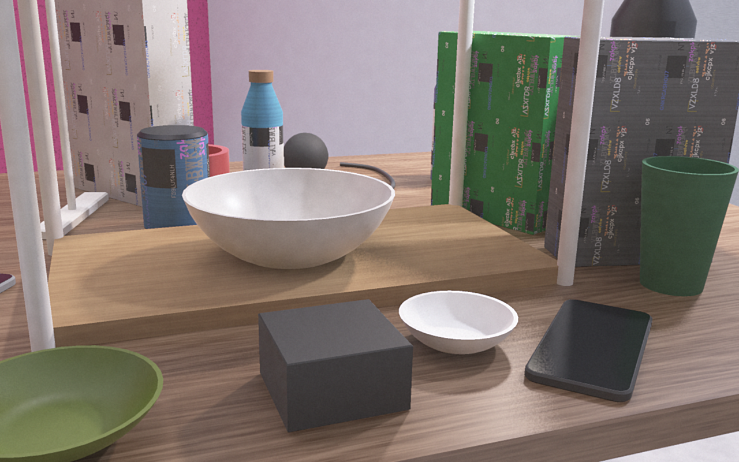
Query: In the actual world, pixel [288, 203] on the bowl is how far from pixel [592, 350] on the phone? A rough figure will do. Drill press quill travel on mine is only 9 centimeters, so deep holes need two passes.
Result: 35 centimeters.
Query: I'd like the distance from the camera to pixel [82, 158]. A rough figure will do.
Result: 94 centimeters.
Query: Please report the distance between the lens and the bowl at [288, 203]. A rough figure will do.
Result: 74 centimeters.
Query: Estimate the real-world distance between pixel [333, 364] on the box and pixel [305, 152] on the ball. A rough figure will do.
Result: 61 centimeters.
